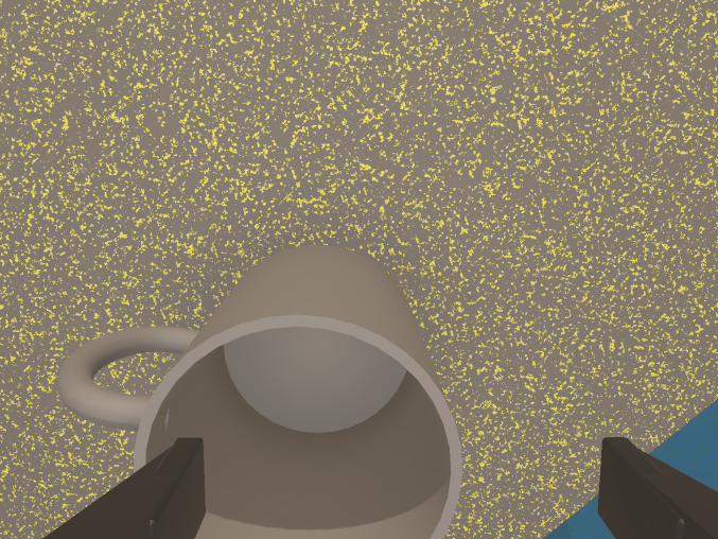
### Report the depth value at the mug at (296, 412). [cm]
Approximately 27.9 cm.

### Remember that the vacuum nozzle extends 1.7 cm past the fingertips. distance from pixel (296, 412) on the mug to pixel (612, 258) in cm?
Approximately 14.9 cm.

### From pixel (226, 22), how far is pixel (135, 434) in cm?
Approximately 17.7 cm.

